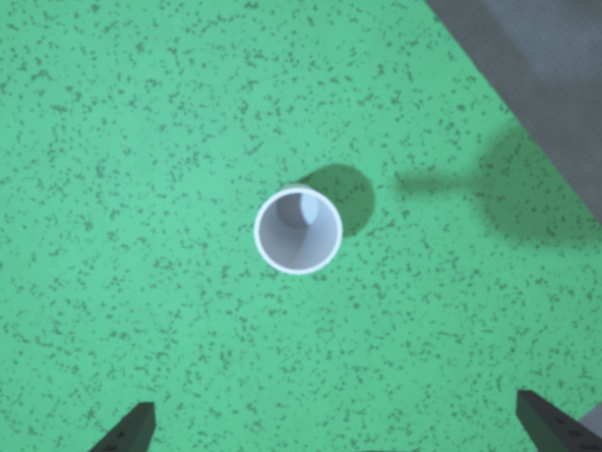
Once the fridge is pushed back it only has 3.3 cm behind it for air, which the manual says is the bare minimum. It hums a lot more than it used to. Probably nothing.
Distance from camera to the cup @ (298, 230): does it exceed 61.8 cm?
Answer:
no
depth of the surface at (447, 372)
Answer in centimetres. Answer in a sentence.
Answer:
I'd estimate 54.8 cm.
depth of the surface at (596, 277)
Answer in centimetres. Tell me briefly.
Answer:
53.1 cm from the camera.
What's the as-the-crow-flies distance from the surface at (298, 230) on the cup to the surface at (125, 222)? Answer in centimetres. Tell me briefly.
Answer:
Straight line: 16.4 cm.
